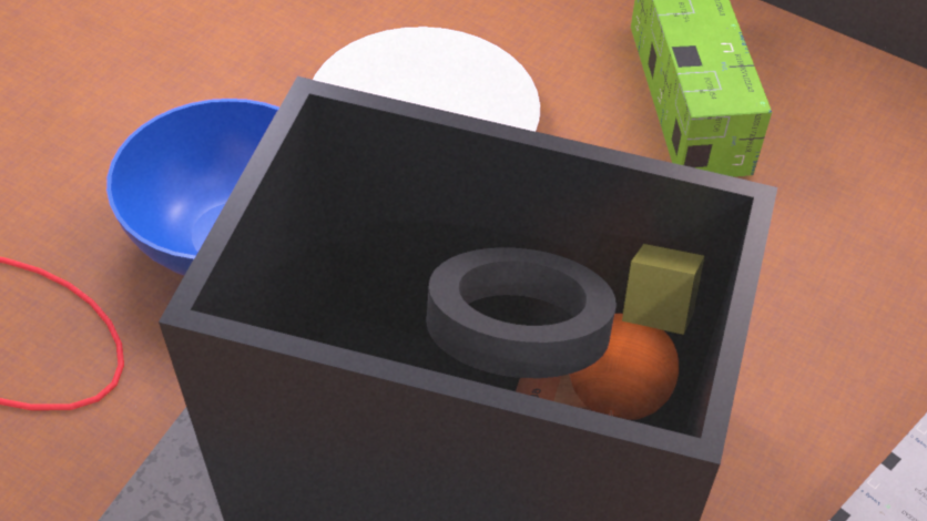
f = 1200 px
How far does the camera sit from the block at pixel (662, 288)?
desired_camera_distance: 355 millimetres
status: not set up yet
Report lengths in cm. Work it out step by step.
Physical size: about 4.1 cm
Edge pixels: (629, 282), (697, 295)
Apparent size = sqrt((697 - 629)^2 + (295 - 282)^2) = 69 px
Depth = focal length * physical size / apparent size = 1200 * 4.1 / 69 = 71.3 cm
